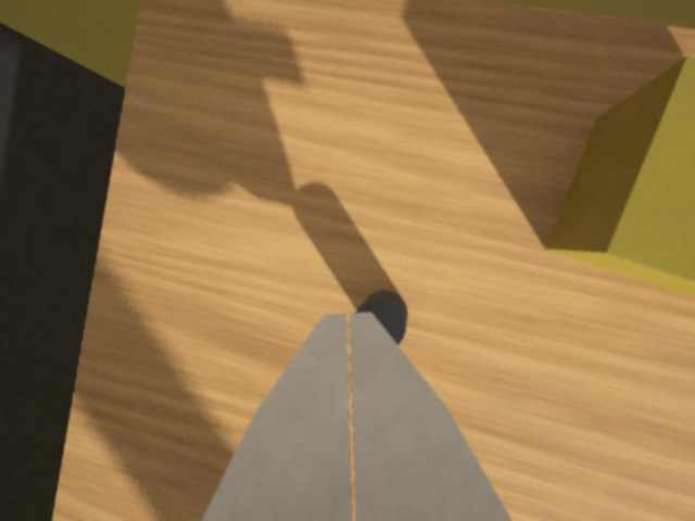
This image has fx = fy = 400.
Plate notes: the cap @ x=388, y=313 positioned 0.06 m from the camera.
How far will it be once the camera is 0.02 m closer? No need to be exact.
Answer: 0.04 m
